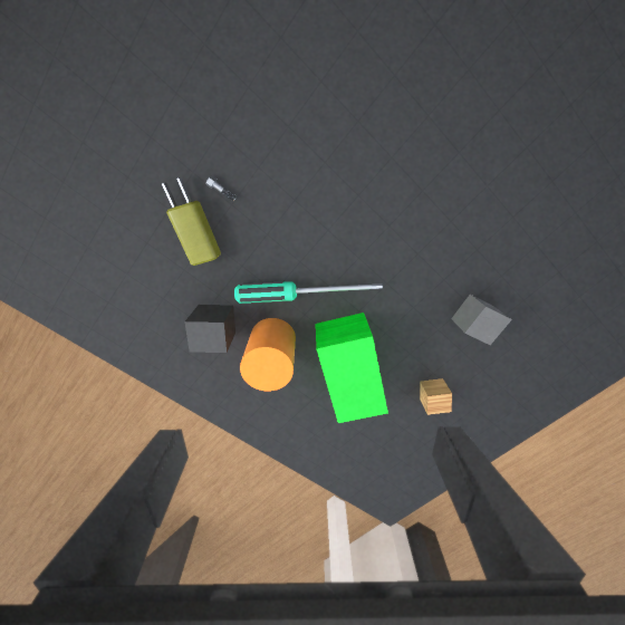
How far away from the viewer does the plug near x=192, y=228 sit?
About 245 mm
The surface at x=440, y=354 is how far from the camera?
About 319 mm
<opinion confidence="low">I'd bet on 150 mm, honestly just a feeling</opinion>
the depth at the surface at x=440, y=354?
About 319 mm
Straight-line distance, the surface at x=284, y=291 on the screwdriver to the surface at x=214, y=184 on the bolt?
About 101 mm
